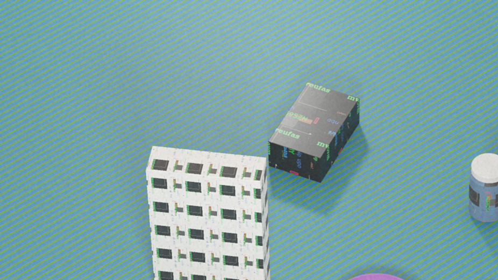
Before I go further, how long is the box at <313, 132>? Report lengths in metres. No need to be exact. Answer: 0.2 m.
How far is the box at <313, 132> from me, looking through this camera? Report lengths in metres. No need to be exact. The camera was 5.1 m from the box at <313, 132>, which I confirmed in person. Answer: 5.1 m.
